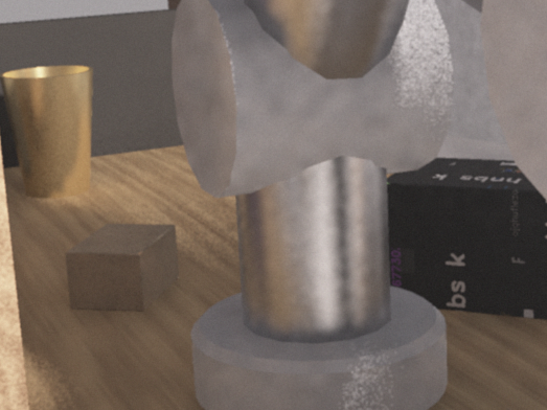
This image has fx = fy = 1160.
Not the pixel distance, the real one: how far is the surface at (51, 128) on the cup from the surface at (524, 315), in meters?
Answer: 0.443
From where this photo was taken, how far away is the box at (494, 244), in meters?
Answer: 0.602
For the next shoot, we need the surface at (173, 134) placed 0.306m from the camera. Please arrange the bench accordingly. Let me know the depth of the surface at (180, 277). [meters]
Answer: 0.704
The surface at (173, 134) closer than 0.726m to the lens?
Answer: No
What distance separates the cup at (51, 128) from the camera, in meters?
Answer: 0.905
